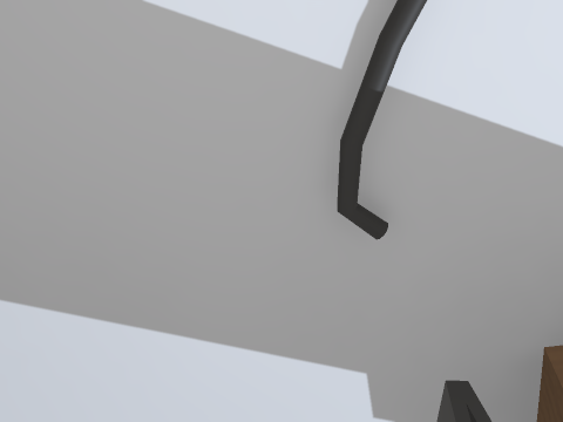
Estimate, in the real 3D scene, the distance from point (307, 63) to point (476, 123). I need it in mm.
28 millimeters

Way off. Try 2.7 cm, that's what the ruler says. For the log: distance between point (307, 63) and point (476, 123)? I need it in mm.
27 millimeters

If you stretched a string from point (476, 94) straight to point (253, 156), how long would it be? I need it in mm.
34 millimeters

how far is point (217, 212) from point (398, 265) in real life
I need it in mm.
33 millimeters

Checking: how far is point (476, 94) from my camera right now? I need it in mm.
87 millimeters

